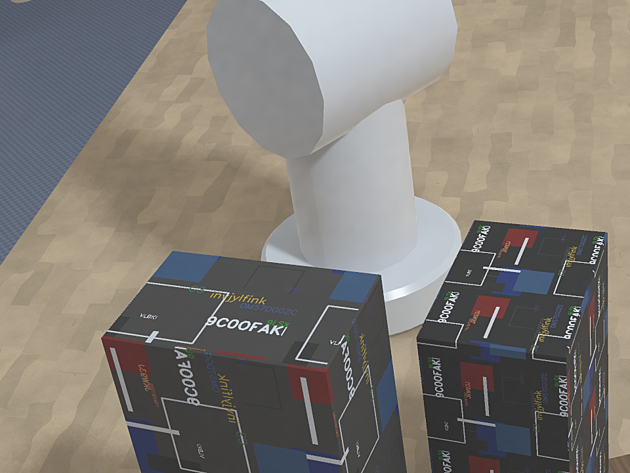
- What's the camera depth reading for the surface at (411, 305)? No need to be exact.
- ~76 cm
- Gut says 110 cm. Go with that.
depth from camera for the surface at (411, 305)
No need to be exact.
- ~76 cm
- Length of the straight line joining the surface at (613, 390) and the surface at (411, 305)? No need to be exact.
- ~14 cm
